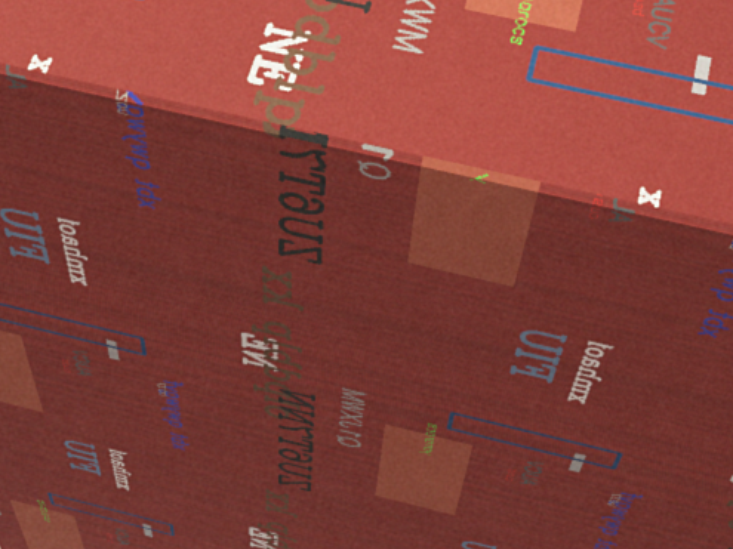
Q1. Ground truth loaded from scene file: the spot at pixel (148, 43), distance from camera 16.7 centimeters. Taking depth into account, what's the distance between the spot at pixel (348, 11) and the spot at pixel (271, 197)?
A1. Approx. 2.3 centimeters

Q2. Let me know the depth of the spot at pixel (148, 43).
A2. 16.7 centimeters

